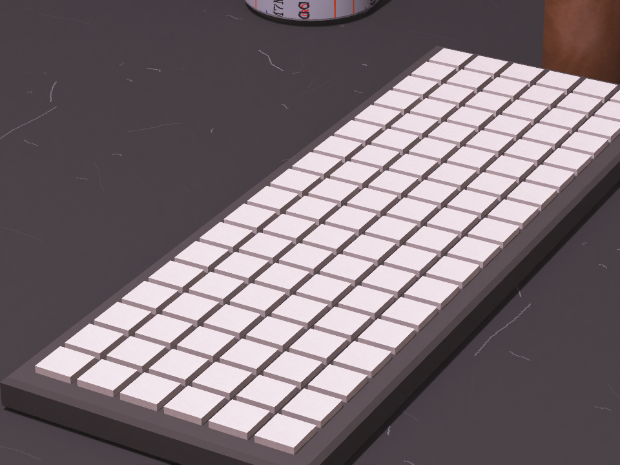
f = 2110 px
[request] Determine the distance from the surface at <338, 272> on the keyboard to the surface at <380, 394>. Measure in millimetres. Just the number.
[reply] 87
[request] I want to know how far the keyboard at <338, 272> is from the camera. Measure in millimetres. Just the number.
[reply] 844
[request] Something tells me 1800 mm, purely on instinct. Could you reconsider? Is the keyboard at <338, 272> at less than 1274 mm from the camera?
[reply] yes
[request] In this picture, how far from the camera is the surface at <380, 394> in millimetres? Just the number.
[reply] 770
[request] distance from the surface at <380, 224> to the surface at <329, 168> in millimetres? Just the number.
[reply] 57
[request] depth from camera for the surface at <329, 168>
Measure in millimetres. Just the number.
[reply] 926
